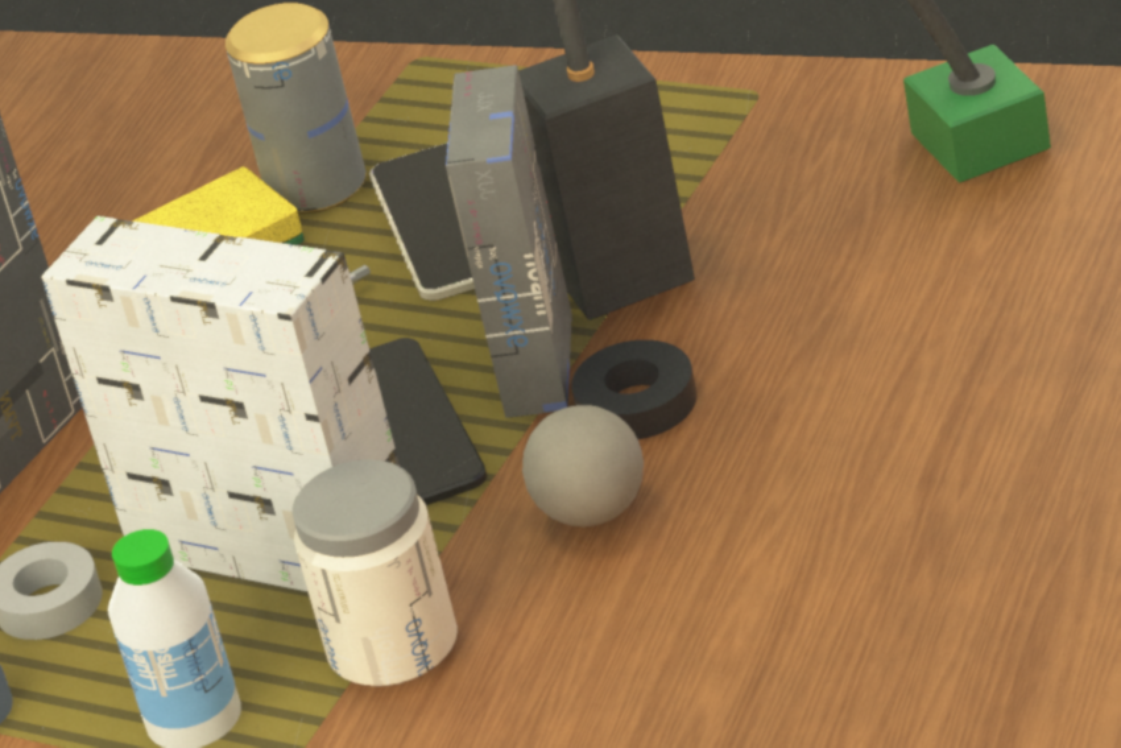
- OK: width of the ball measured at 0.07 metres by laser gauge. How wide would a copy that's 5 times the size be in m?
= 0.35
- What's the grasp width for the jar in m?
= 0.08
